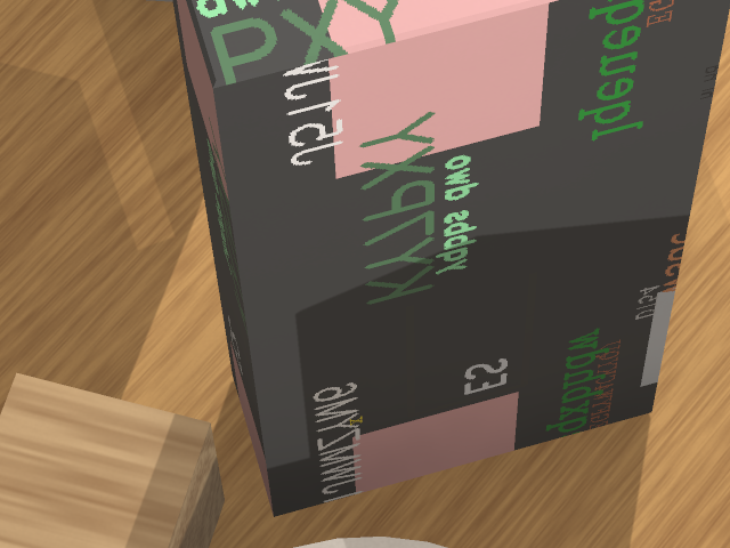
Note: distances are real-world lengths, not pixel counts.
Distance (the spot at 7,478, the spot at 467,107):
14.7 centimeters
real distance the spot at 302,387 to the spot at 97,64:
14.1 centimeters
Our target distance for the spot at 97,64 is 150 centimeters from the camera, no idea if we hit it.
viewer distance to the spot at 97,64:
61.7 centimeters
